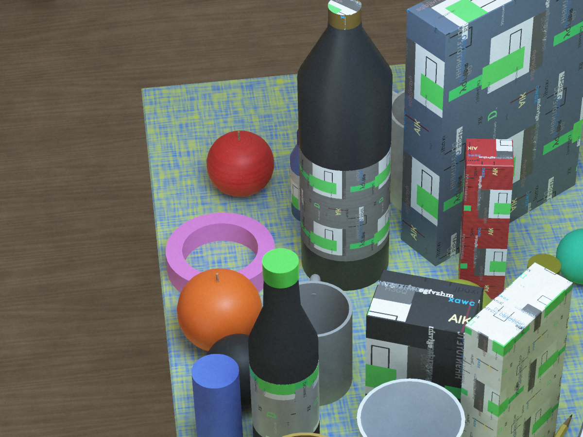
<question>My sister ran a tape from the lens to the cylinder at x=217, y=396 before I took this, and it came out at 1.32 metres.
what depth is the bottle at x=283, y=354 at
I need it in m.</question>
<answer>1.27 metres</answer>
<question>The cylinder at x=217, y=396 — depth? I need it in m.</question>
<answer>1.32 metres</answer>
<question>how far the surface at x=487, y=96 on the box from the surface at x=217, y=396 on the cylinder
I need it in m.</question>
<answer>0.34 metres</answer>
